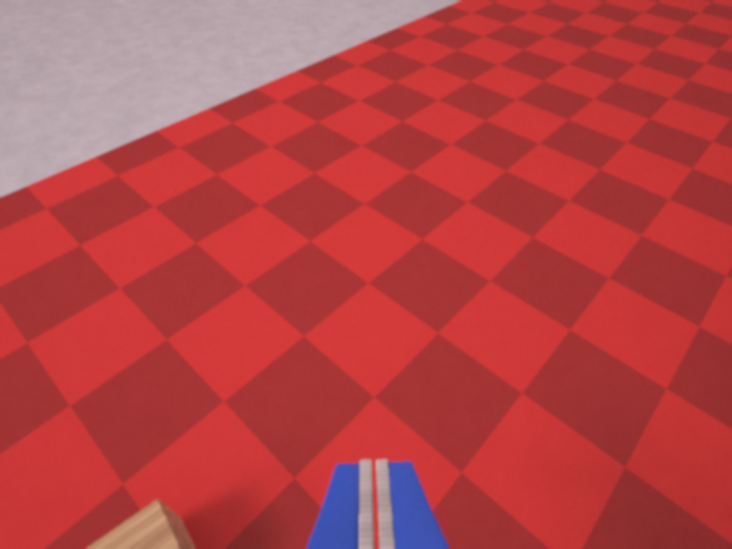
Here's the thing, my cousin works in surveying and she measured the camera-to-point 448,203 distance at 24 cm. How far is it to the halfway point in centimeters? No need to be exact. That would be 12 cm.
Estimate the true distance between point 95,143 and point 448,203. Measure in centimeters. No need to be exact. I get 134 cm.
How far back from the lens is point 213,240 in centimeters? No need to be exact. The camera is 22 cm from point 213,240.
